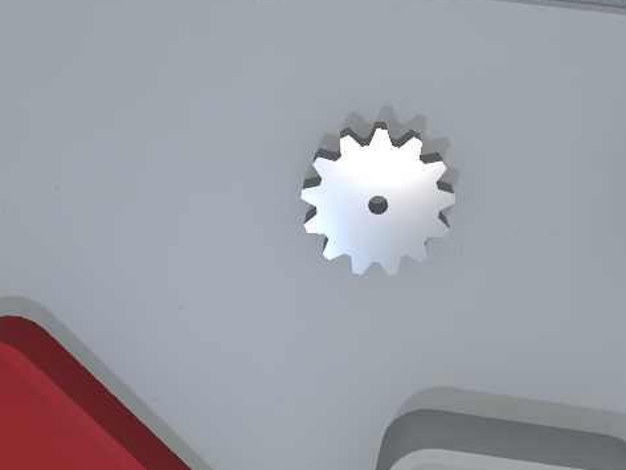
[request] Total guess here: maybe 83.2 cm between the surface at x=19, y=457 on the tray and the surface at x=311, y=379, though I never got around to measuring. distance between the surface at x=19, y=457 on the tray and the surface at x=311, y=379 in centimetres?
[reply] Somewhere around 12.2 centimetres.
